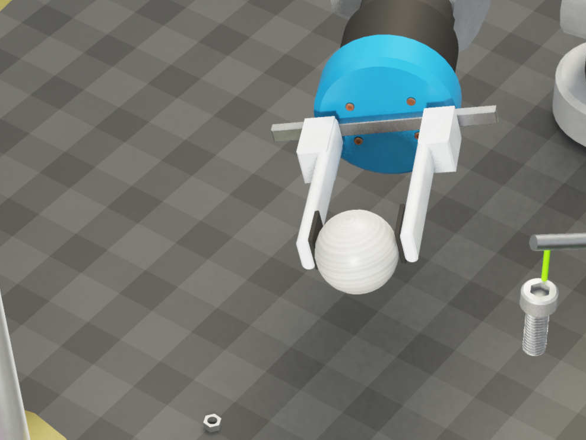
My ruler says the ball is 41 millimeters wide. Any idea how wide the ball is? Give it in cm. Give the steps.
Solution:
Real size = 4.1 cm (given)
There's nothing to calculate: the width is 4.1 cm.
